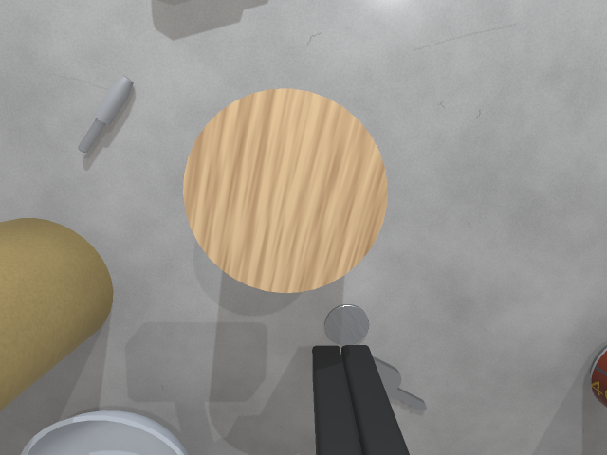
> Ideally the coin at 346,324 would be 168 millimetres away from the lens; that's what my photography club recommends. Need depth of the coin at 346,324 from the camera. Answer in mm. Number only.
156
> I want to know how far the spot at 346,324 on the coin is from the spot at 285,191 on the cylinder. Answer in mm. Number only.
103
